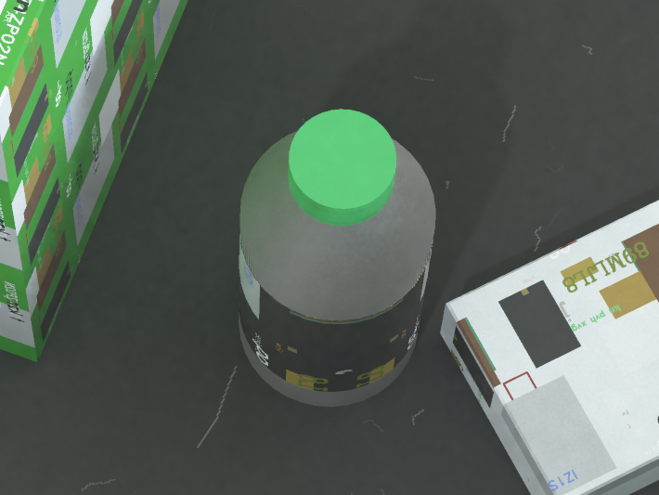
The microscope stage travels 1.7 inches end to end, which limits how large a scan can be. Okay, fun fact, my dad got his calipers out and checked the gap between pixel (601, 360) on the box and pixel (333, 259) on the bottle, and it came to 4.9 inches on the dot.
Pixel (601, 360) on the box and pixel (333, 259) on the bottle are 4.9 inches apart.
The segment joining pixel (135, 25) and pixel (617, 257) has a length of 7 inches.
